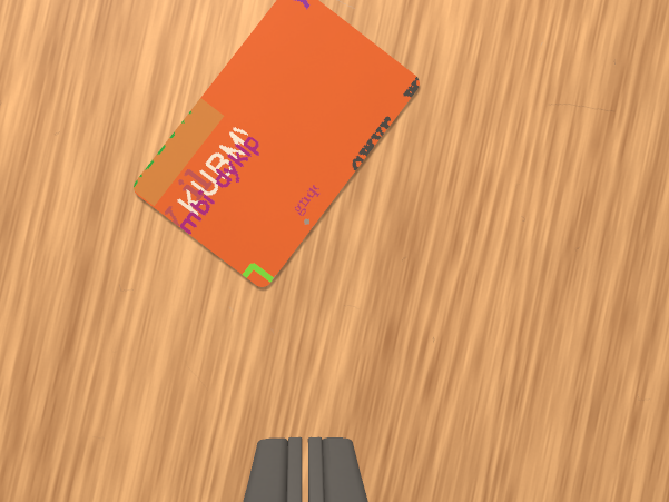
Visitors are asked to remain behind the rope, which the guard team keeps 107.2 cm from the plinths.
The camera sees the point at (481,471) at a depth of 21.5 cm.
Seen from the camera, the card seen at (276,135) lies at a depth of 20.8 cm.
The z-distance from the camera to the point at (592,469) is 21.8 cm.
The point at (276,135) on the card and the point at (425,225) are 5.7 cm apart.
